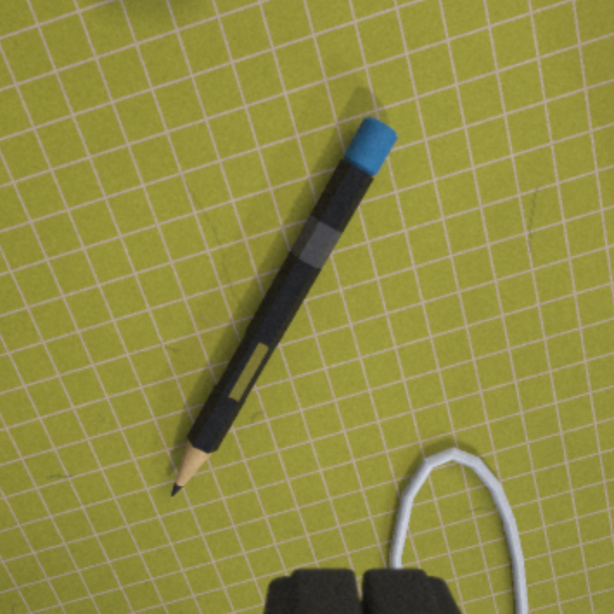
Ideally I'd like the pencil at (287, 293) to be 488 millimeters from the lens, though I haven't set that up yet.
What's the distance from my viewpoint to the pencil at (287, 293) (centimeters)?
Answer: approx. 16.9cm
